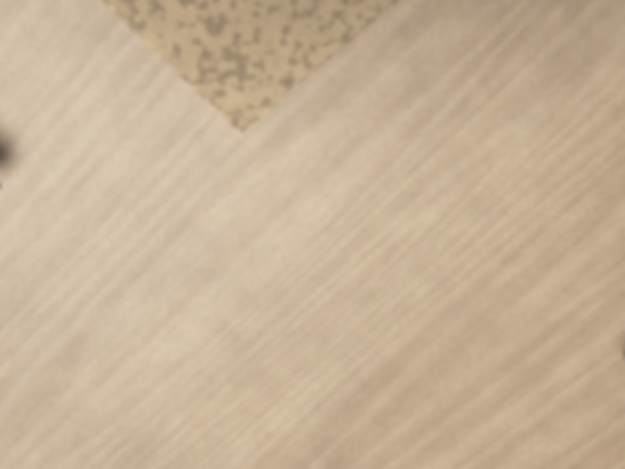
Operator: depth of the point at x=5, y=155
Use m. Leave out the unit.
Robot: 0.208
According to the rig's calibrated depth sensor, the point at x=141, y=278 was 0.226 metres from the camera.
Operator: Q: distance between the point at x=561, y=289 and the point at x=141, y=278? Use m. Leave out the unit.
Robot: 0.1
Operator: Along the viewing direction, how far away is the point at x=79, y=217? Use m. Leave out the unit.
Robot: 0.217
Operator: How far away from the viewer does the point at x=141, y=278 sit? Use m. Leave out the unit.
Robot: 0.226
